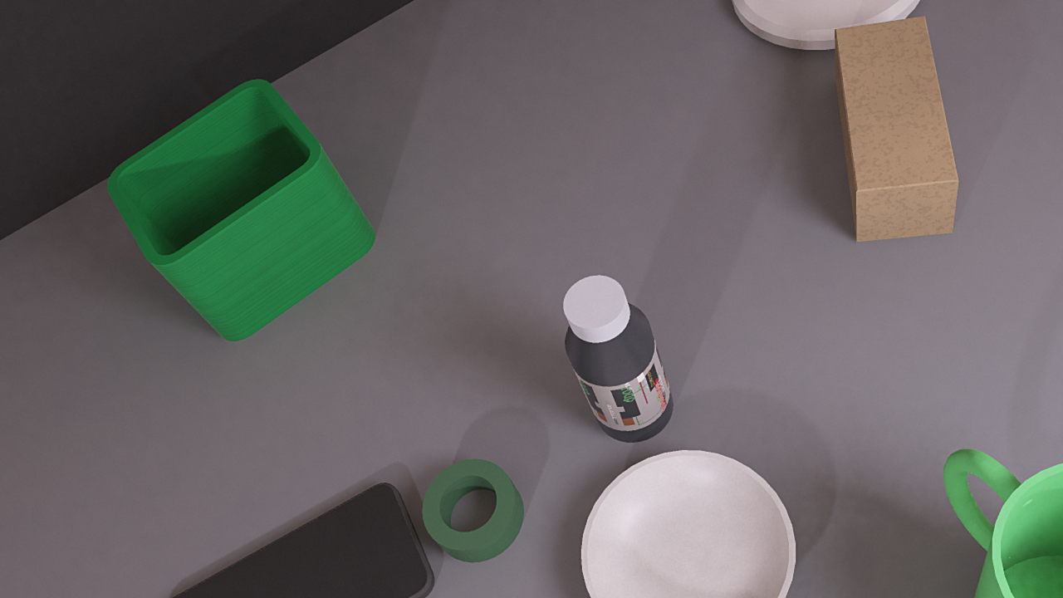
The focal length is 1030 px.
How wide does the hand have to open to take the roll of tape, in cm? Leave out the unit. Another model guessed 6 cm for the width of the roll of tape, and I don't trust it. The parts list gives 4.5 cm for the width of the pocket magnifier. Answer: 5.1
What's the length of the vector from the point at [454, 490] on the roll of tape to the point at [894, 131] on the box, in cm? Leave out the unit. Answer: 31.5
